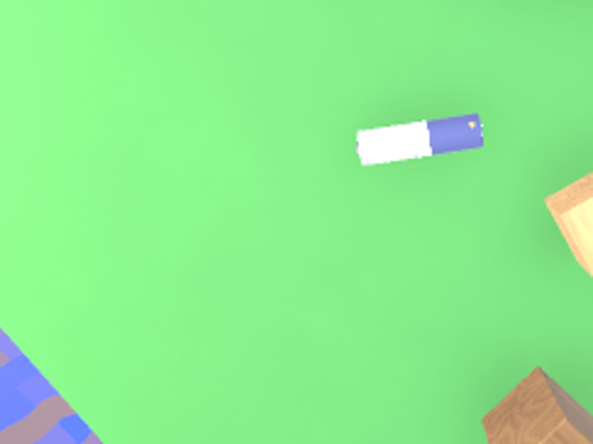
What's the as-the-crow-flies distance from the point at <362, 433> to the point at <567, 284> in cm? About 11 cm.
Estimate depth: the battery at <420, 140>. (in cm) About 35 cm.
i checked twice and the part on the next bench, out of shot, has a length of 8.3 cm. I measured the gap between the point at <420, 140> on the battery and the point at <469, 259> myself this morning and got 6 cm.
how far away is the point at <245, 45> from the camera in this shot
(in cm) About 36 cm.
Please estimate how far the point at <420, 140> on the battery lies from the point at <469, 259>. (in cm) 6 cm.
